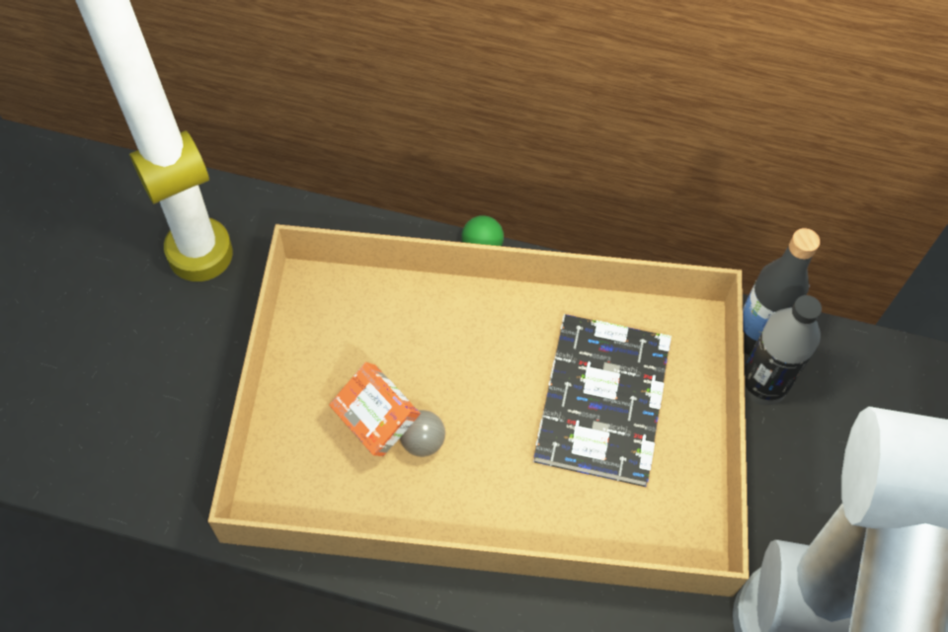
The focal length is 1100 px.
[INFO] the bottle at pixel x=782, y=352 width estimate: 6 cm
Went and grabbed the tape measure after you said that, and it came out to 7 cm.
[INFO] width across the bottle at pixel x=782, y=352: 7 cm
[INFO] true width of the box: 10 cm
